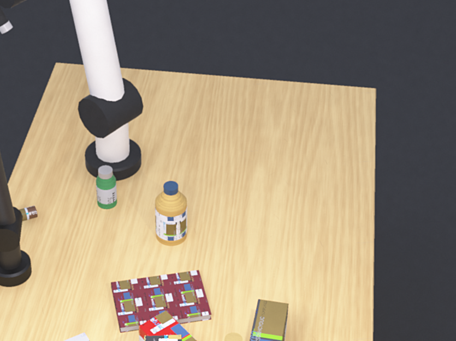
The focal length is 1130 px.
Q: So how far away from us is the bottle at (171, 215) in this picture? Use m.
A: 2.26 m.
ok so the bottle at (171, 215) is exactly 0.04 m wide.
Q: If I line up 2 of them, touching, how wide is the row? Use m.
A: 0.08 m.
